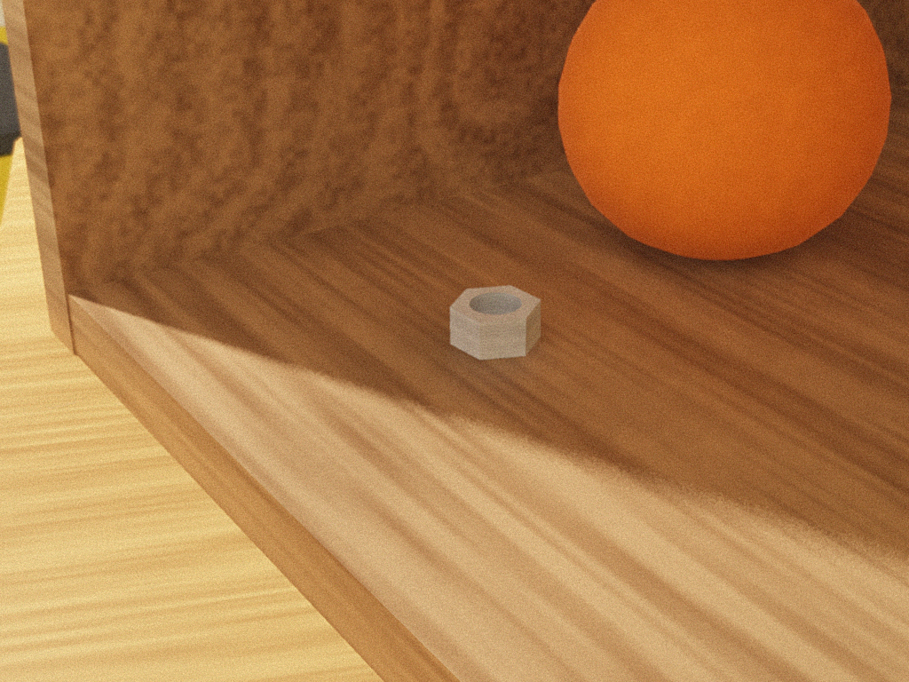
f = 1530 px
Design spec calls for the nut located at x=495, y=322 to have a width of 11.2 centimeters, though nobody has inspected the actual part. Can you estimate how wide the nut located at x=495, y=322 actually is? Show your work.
Depth ≈ 30.5 cm
Edge pixels: (450, 326), (539, 319)
Size in pixels = sqrt((539 - 450)^2 + (326 - 319)^2) = 89 px
Actual size = depth * size in pixels / focal length = 30.5 * 89 / 1530 = 1.8 cm
